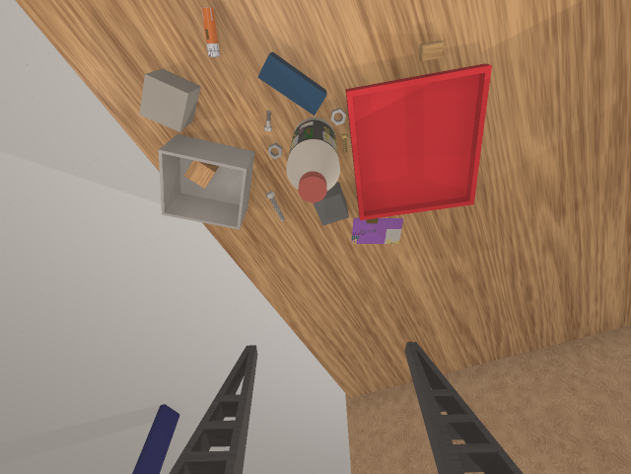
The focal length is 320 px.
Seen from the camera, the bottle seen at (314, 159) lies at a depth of 13.4 in.
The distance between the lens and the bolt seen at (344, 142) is 18.1 in.
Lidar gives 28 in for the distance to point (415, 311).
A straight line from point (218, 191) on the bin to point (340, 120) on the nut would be 9.3 in long.
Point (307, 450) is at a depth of 102.6 in.
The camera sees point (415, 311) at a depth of 28 in.
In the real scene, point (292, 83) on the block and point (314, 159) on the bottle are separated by 5 in, point to point.
